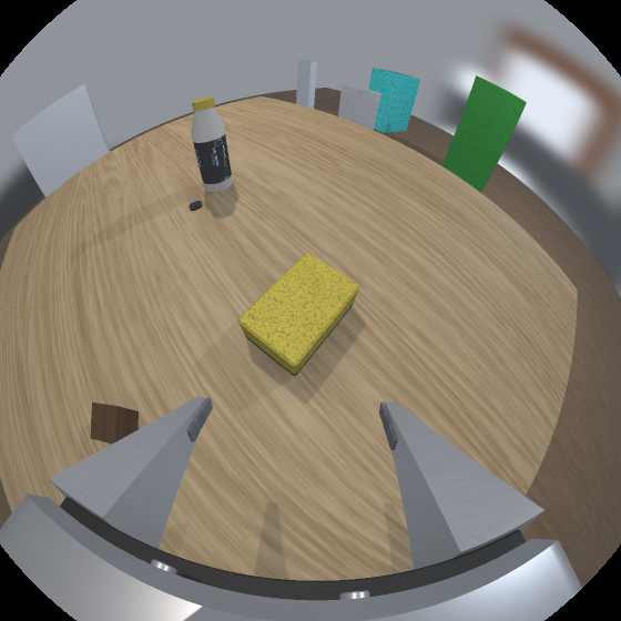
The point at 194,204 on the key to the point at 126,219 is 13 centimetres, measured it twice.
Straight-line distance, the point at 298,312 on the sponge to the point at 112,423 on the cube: 18.6 centimetres.
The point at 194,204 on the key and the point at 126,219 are 13 centimetres apart.
